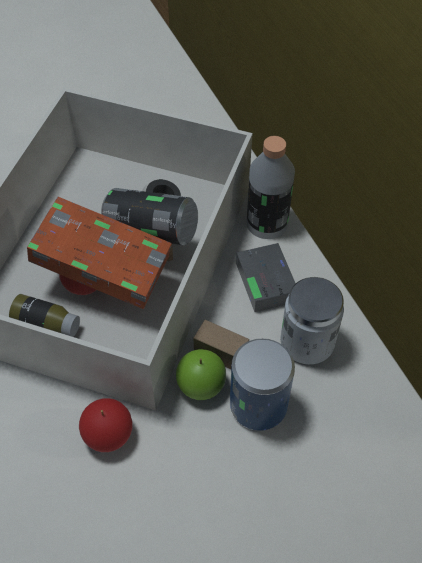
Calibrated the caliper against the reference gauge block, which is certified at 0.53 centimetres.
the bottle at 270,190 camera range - 102.1 centimetres
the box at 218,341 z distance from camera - 96.3 centimetres
